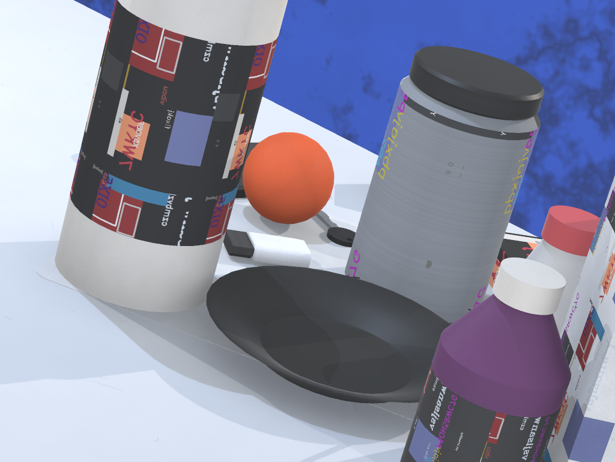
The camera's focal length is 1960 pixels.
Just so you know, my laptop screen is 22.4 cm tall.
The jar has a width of 8.2 cm.
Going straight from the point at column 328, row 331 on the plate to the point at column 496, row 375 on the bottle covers 23.6 cm.
